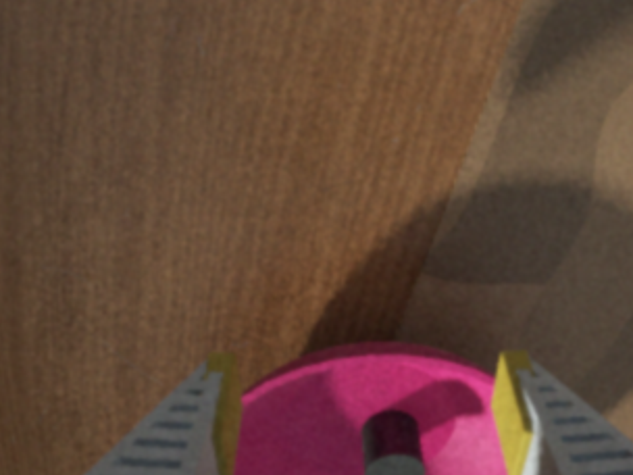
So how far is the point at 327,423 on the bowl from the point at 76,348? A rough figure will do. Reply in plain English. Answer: About 4 inches.
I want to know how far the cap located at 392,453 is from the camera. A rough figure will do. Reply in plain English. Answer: Its depth is about 9 inches.
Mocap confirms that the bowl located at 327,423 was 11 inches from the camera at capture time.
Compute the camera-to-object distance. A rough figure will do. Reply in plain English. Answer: 11 inches from the camera.
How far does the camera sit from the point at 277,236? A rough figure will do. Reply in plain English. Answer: Depth: 10 inches.
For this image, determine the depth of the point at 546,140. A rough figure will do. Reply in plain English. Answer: Depth: 9 inches.
